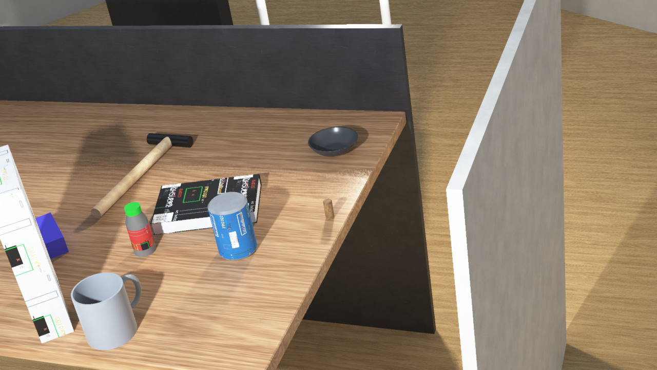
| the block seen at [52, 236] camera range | 1.87 m. |
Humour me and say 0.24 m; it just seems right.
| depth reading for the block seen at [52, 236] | 1.87 m. |
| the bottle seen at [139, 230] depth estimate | 1.79 m. |
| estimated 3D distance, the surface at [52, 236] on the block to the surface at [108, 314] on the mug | 0.37 m. |
